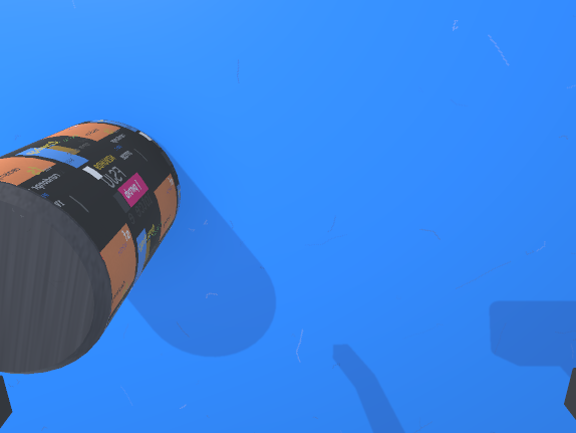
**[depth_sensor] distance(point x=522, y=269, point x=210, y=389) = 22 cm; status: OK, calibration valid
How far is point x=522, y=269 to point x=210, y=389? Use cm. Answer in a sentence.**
It comes to 22 cm.

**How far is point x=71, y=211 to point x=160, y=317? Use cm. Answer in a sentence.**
It comes to 16 cm.

